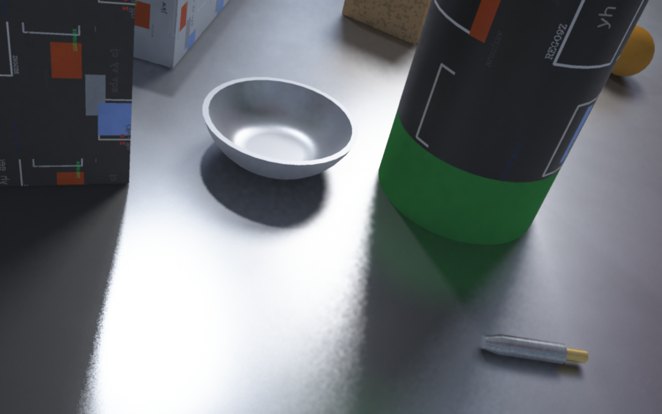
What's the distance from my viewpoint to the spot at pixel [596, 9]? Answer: about 0.263m
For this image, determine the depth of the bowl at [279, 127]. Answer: about 0.375m
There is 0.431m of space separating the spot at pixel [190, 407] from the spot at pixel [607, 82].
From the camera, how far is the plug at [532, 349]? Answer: about 0.282m
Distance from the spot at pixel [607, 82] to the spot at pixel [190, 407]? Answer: 0.431m
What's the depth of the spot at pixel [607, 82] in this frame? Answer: about 0.532m
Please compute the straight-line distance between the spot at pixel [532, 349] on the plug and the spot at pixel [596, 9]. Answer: about 0.138m
